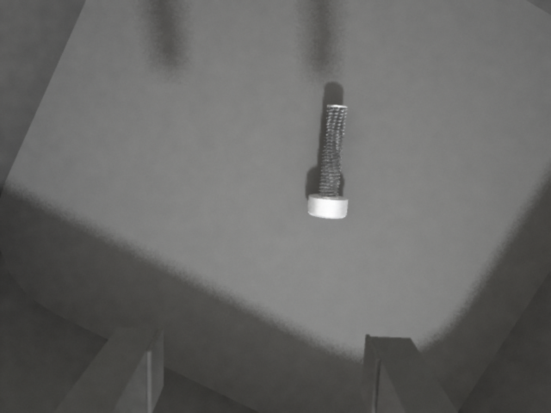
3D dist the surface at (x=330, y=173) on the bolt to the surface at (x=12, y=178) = 16 centimetres
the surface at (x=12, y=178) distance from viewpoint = 24 centimetres
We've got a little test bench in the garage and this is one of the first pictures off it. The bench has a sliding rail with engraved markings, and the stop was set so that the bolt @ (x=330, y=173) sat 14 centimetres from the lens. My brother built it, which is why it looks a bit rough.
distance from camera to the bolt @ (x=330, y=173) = 14 centimetres
